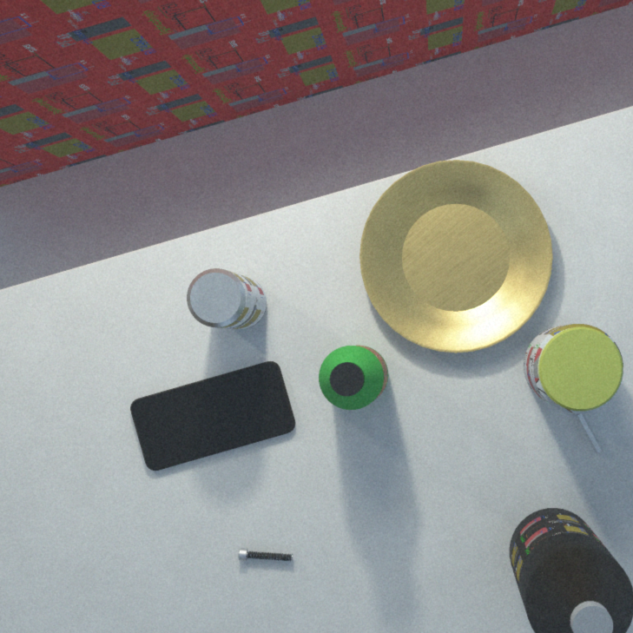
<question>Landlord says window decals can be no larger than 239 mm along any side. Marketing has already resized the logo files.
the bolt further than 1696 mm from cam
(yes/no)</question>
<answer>No</answer>
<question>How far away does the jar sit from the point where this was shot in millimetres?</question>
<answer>Seen from the camera, the jar lies at a depth of 1027 mm.</answer>
